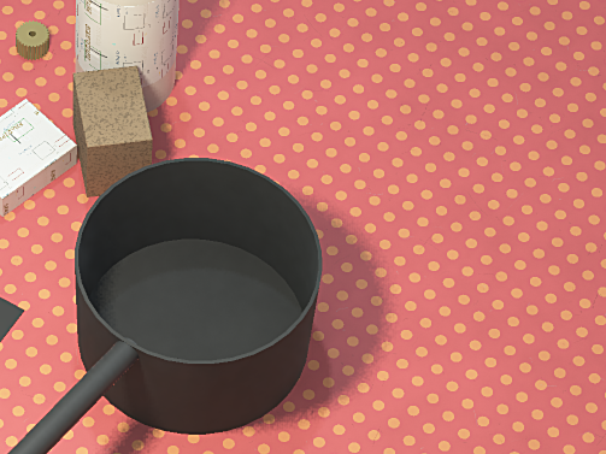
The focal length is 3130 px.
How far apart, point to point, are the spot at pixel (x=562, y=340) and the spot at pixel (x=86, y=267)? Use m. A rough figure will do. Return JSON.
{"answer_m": 0.4}
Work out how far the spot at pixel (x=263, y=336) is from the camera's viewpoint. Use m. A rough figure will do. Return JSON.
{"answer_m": 2.6}
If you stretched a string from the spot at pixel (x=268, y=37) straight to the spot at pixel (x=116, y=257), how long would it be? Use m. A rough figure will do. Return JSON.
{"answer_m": 0.3}
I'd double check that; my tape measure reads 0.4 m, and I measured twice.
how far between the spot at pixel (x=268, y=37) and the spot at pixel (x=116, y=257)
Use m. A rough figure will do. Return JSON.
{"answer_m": 0.4}
